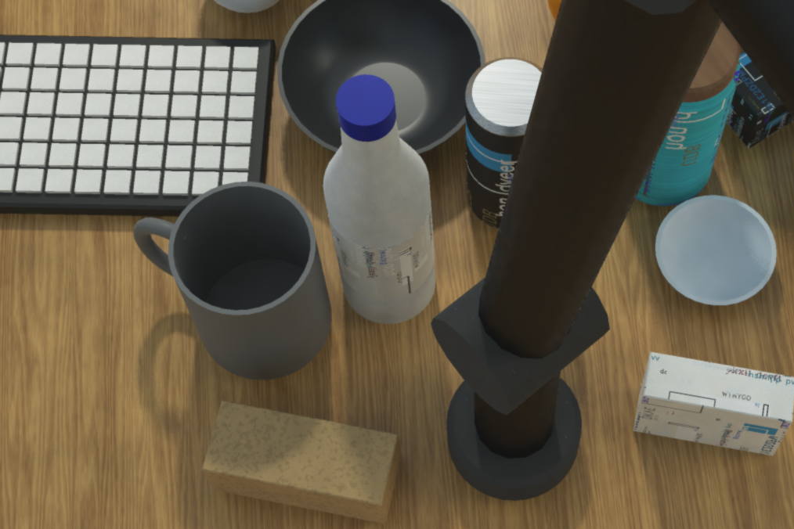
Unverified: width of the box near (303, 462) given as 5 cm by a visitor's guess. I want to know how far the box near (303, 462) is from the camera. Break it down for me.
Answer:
Real span ≈ 5.5 cm
Edge pixels: (293, 504), (310, 417)
Apparent span = √((310 − 293)² + (504 − 417)²) = 89 px
Focal length ≈ 1570 px
Distance = focal length × real span ÷ apparent span = 1570 × 5.5 ÷ 89 = 97.0 cm
